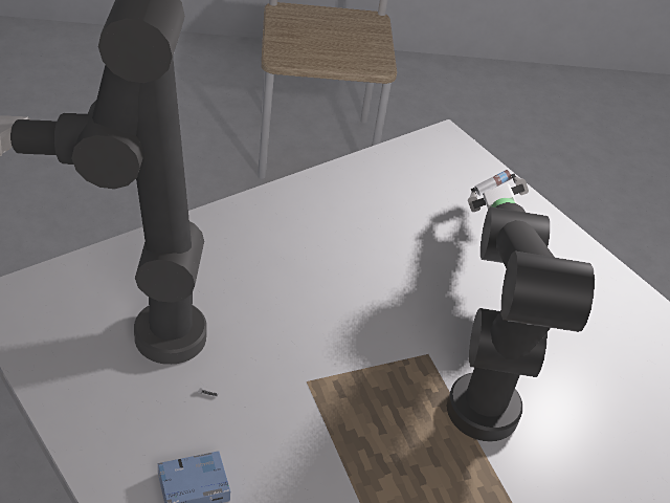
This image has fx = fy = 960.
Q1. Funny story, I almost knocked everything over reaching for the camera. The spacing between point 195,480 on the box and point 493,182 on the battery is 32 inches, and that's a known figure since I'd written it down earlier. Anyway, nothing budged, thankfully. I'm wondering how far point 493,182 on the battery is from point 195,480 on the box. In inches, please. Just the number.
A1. 32

